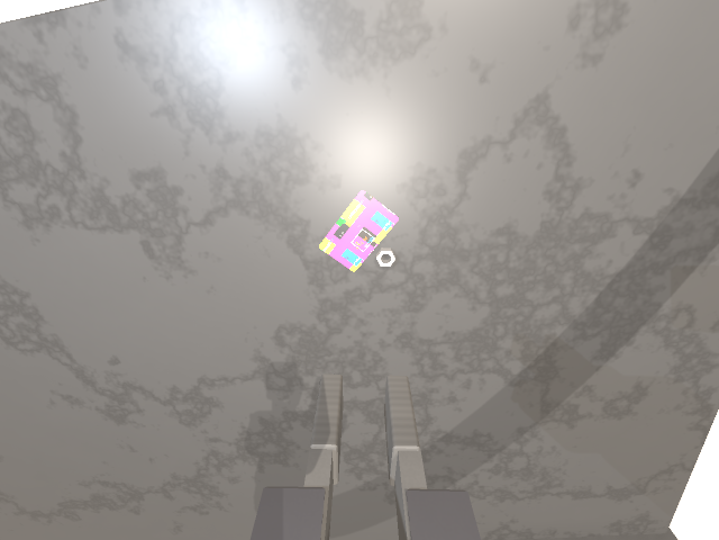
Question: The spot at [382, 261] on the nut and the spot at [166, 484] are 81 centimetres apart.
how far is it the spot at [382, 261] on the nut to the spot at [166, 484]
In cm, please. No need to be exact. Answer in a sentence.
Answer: Taking depth into account, the spot at [382, 261] on the nut and the spot at [166, 484] are 81 centimetres apart.

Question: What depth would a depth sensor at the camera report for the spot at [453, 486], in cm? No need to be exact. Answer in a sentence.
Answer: Along the camera's viewing axis, the spot at [453, 486] is 77 centimetres out.

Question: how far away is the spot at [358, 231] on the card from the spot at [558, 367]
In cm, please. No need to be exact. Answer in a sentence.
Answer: As the crow flies, the spot at [358, 231] on the card to the spot at [558, 367] is 46 centimetres.

